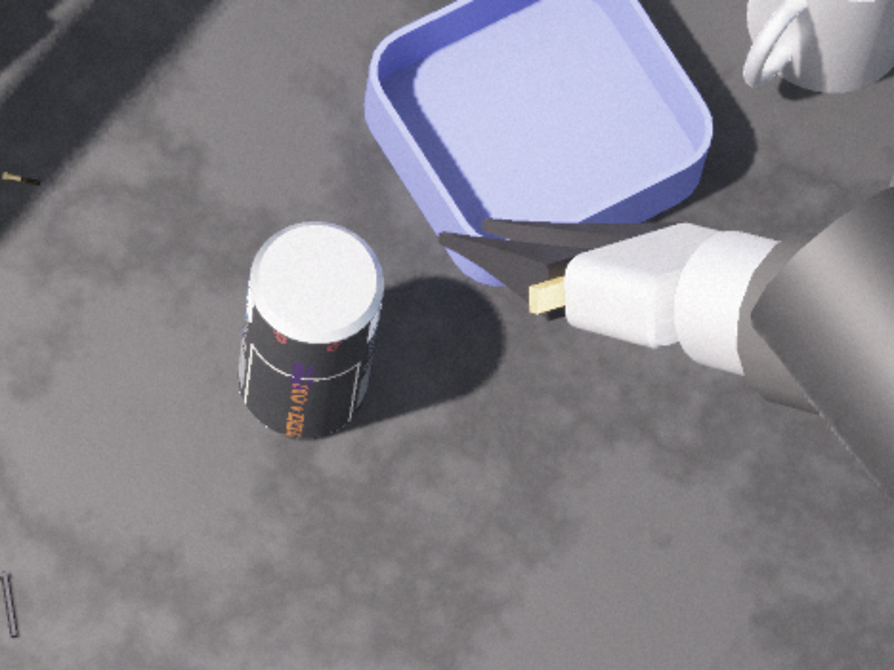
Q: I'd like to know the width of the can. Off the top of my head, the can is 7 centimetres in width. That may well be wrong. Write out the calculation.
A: Depth ≈ 297.3 cm
Edge pixels: (244, 319), (373, 340)
Size in pixels = √((373 - 244)² + (340 - 319)²) = 131 px
Focal length ≈ 6060 px
Actual size = depth · size in pixels / focal length = 297.3 · 131 / 6060 = 6.4 cm
